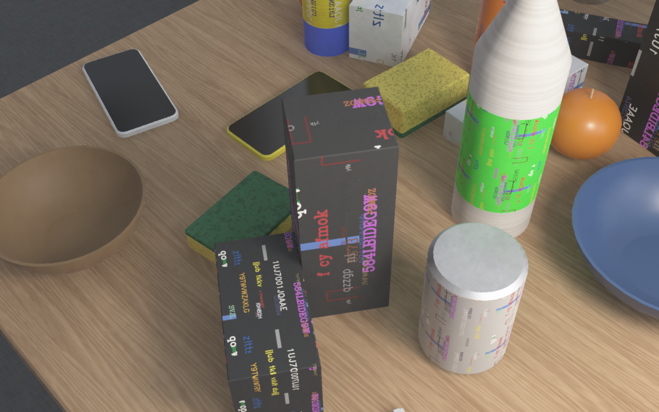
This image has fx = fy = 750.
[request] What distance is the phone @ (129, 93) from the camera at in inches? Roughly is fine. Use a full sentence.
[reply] Measured from the camera, the phone @ (129, 93) is 34 inches away.
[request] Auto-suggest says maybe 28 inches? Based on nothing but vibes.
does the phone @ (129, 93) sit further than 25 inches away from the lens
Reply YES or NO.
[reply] YES
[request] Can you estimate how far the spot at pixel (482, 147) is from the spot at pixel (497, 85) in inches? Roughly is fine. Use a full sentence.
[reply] A string stretched from the spot at pixel (497, 85) to the spot at pixel (482, 147) would measure 3 inches.
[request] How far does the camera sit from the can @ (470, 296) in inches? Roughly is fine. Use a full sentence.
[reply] The z-distance from the camera to the can @ (470, 296) is 21 inches.
